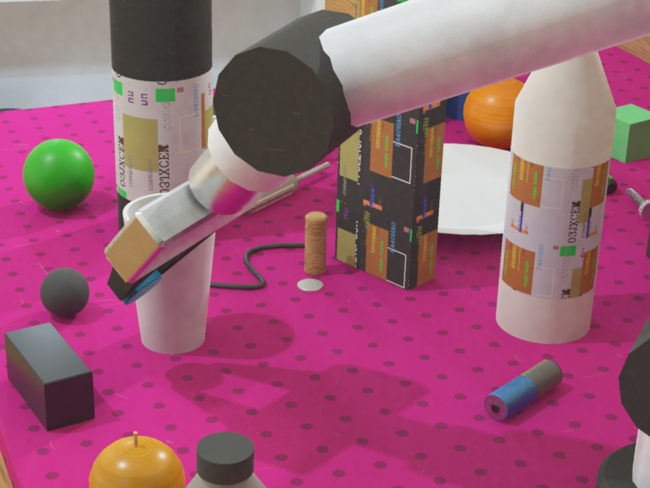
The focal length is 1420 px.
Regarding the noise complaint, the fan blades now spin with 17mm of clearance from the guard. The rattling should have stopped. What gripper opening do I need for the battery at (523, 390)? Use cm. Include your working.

Distance ≈ 102.8 cm
Opposite edges: (515, 378), (531, 401)
Apparent size = √((531 - 515)² + (401 - 378)²) = 28 px
Real size = distance × apparent size / focal length = 102.8 × 28 / 1420 = 2.0 cm
